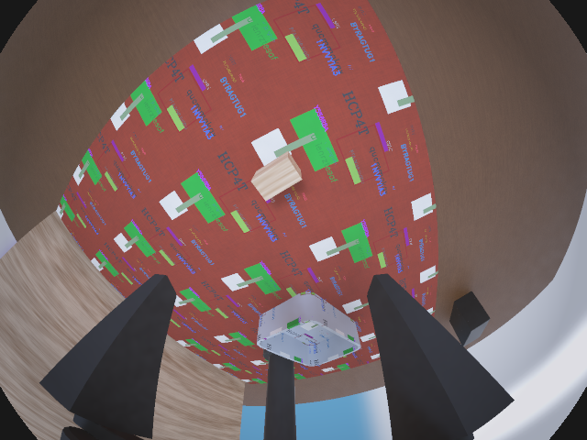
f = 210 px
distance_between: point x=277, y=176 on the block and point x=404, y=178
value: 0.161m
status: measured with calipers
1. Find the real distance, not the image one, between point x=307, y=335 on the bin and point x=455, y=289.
1.779m
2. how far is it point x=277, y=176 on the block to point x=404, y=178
0.161m
